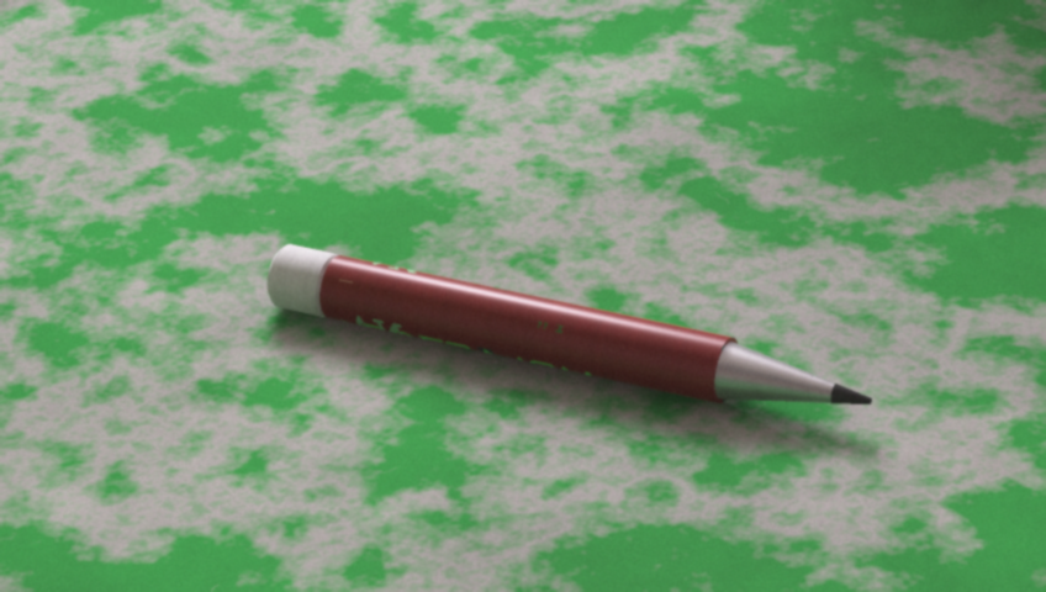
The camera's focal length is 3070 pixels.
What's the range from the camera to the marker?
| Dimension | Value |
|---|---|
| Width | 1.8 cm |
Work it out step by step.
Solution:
Physical size ≈ 1.8 cm, as given
Endpoints: (563, 369), (576, 305)
Size in the image = √((576 - 563)² + (369 - 305)²) = 65 px
Depth = focal length × physical size / size in the image = 3070 × 1.8 / 65 = 85.0 cm
